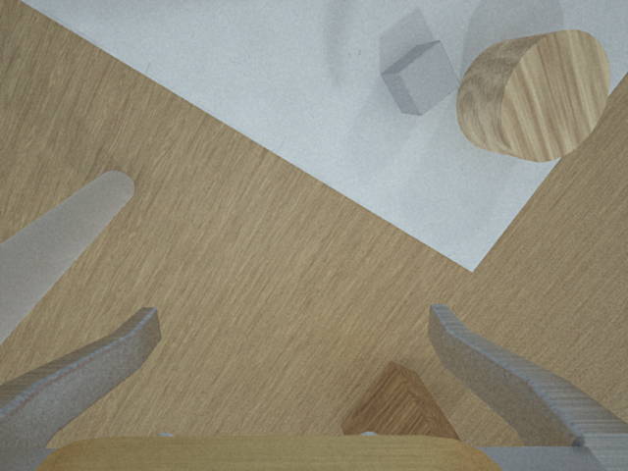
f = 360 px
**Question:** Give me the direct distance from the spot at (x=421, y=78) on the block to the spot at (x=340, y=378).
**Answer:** 139.9 centimeters.

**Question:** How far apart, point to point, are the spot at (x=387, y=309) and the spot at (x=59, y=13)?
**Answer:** 130.1 centimeters.

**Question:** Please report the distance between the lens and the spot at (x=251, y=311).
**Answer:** 122.2 centimeters.

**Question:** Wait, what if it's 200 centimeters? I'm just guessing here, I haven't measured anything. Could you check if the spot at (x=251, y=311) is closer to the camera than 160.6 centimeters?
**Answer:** Yes.

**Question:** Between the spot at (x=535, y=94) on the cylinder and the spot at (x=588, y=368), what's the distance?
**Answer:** 208.8 centimeters.

